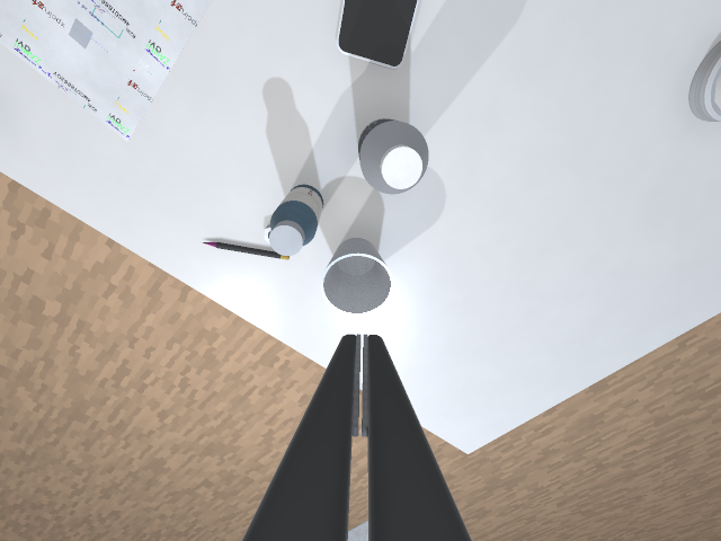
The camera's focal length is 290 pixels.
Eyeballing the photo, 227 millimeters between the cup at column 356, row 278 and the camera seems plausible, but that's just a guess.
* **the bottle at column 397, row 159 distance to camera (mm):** 213
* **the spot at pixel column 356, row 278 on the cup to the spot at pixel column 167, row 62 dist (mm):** 318
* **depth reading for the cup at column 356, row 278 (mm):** 417
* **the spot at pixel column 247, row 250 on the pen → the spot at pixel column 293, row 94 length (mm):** 198
